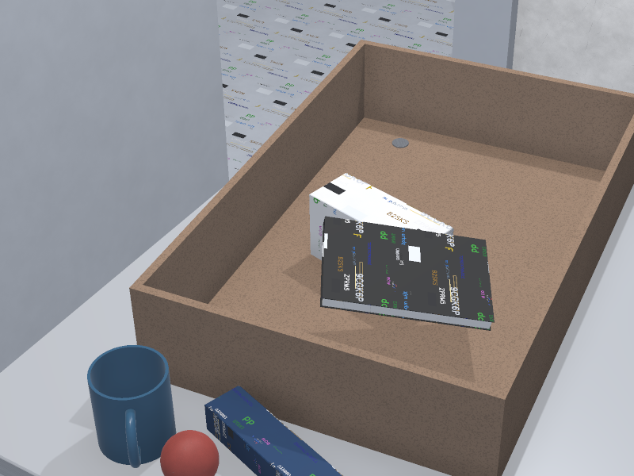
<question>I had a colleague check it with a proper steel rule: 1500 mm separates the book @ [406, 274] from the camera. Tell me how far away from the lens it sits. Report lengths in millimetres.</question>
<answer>1500</answer>
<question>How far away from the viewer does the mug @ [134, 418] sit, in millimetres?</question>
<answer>1347</answer>
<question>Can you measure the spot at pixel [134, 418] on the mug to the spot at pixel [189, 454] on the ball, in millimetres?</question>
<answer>74</answer>
